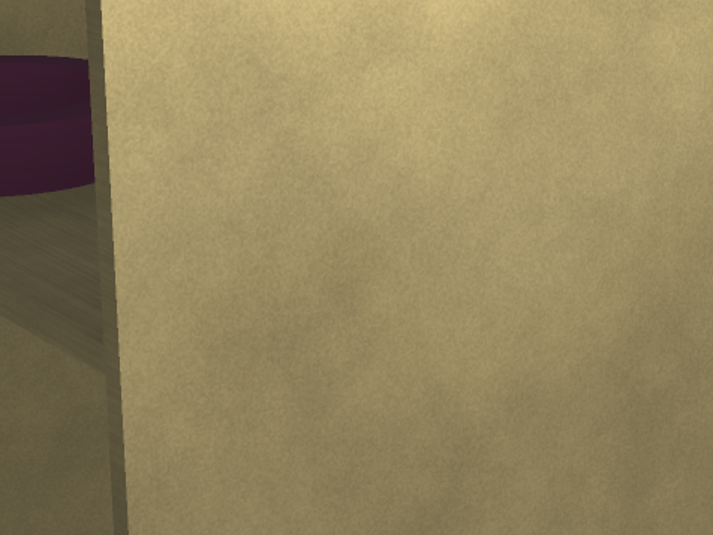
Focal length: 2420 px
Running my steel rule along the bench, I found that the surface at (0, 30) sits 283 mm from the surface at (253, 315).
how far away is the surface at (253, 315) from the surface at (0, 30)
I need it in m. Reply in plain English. A straight line from the surface at (0, 30) to the surface at (253, 315) would be 0.283 m long.
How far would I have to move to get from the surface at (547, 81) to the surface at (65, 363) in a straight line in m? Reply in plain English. A string stretched from the surface at (547, 81) to the surface at (65, 363) would measure 0.322 m.
